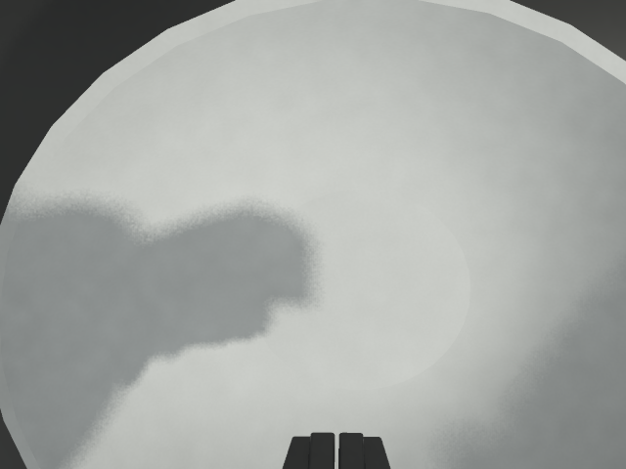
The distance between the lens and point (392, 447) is 16.4 cm.
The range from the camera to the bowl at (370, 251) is 15 cm.
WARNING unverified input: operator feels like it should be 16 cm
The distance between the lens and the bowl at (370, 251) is 15 cm.
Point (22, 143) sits 15 cm from the camera.
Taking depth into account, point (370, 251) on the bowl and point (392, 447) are 6.7 cm apart.
